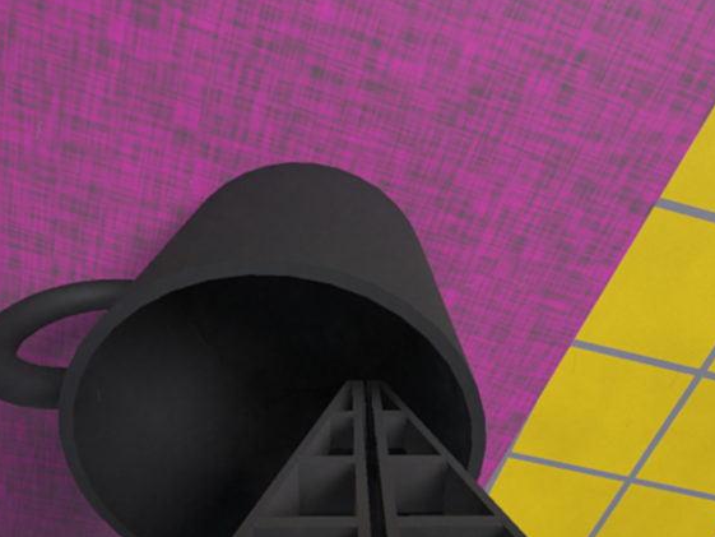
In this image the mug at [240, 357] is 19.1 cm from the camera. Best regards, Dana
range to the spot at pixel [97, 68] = 15.3 cm
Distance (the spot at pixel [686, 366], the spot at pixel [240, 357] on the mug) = 17.6 cm
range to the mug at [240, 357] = 19.1 cm
